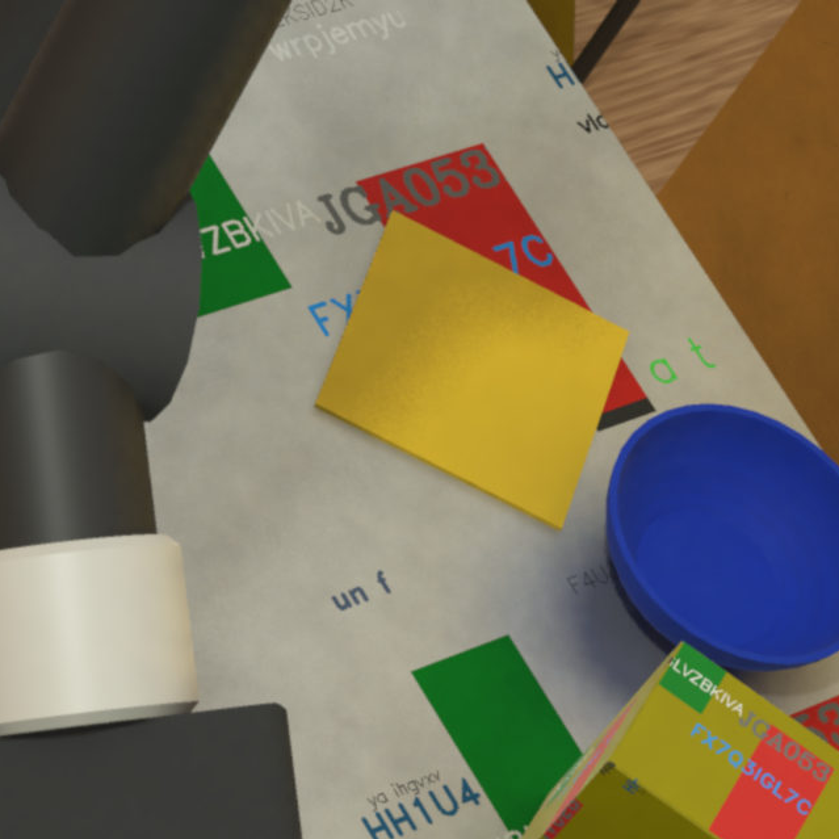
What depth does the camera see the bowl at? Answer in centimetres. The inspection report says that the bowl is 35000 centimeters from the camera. I think there's been a mix-up: it looks like 165 centimeters, not 35000 centimeters.
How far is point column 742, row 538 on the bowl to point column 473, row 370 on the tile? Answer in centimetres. 12 centimeters.
